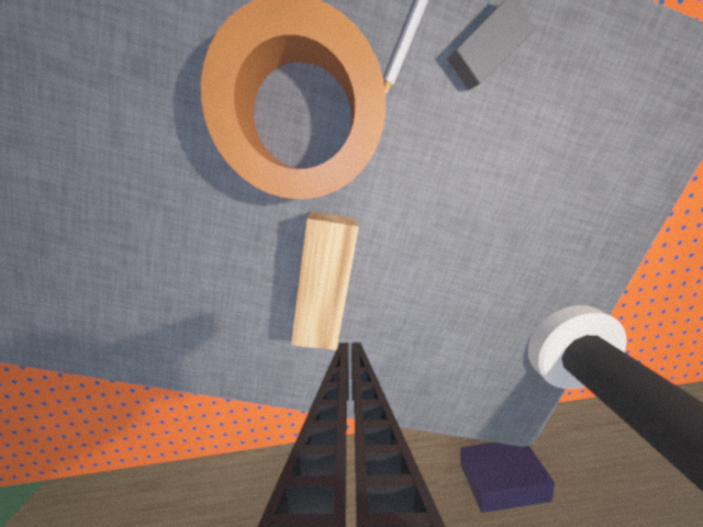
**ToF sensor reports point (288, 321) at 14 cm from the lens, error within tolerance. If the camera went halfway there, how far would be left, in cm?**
7 cm

